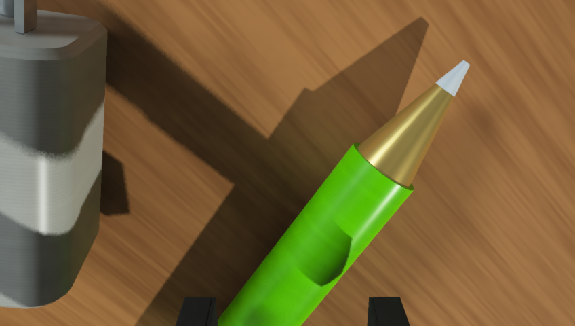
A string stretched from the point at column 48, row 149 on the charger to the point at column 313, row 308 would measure 70 mm.
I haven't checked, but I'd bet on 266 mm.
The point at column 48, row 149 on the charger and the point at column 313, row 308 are 70 mm apart.
